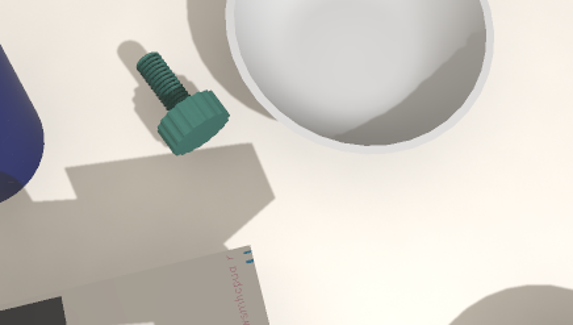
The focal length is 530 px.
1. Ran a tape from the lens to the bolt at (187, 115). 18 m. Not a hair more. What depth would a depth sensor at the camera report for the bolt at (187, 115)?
18 m can't be right. It looks like about 17.5 centimetres.
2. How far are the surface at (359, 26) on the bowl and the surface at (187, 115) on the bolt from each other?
Approximately 8.2 centimetres
